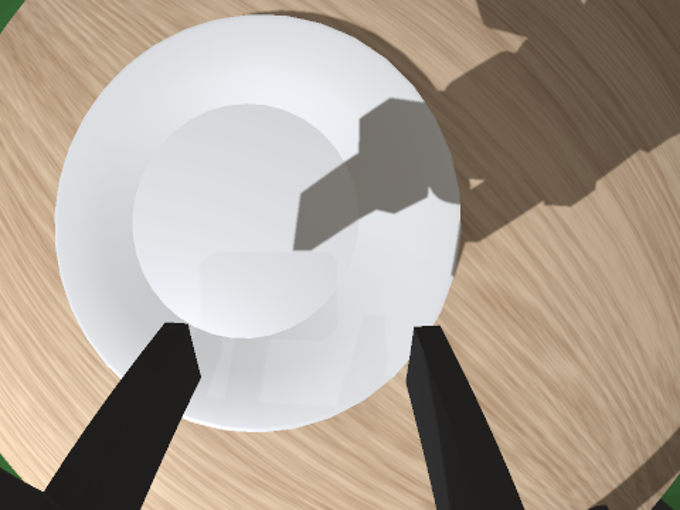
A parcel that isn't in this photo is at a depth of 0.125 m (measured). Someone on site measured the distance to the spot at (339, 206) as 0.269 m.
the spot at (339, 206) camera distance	0.269 m
